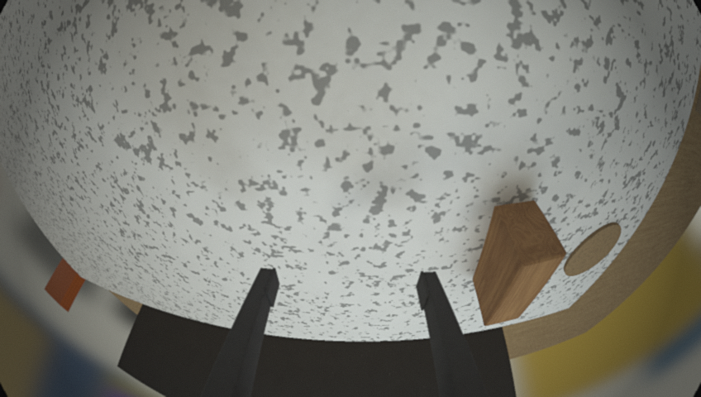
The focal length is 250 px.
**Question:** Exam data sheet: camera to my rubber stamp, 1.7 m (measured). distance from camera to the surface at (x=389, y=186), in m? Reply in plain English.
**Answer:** The depth is 0.14 m.

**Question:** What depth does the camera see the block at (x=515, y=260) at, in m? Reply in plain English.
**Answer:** Looks like 0.11 m.

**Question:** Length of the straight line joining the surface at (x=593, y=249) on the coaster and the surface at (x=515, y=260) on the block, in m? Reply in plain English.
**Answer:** roughly 0.18 m

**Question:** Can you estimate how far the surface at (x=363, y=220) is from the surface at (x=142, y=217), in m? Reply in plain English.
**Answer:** Around 0.21 m, point to point.

